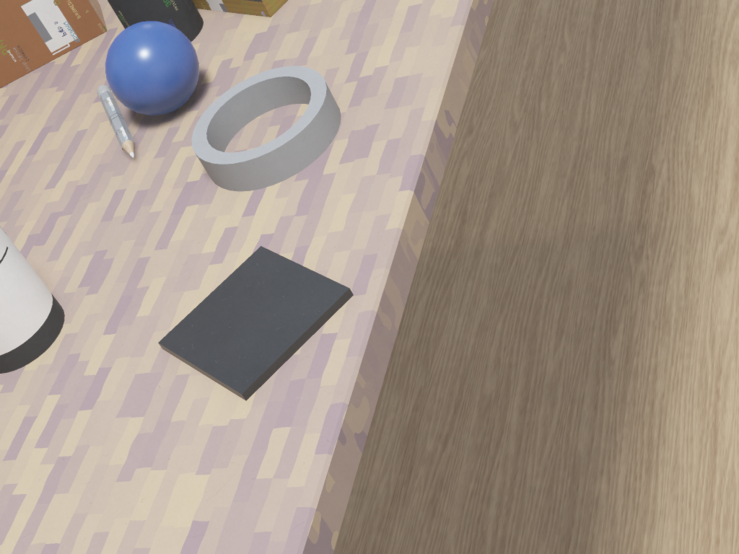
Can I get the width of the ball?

about 6.5 cm

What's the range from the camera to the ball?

about 98.1 cm

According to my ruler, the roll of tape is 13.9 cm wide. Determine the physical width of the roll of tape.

13.9 cm

